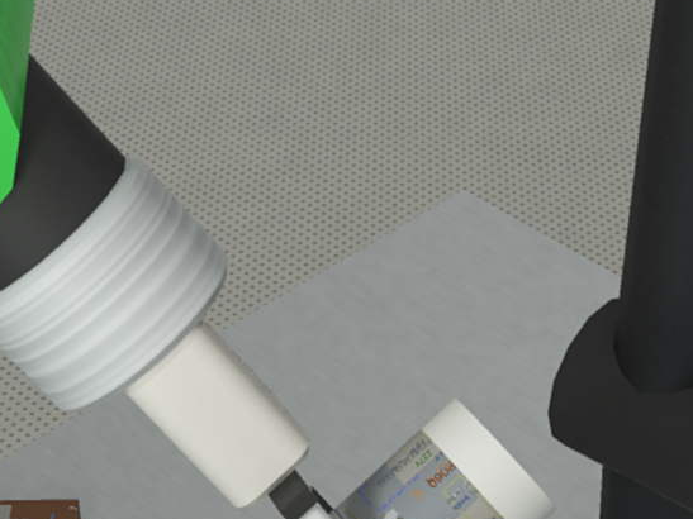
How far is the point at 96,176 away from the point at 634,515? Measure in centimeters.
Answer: Around 39.9 cm.
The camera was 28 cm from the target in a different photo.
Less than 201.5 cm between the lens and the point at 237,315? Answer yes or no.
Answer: No.
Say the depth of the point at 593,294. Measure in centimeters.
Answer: Around 130.3 cm.
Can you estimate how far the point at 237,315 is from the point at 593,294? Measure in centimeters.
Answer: Around 146 cm.
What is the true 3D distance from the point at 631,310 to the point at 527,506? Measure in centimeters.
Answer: Around 23.3 cm.
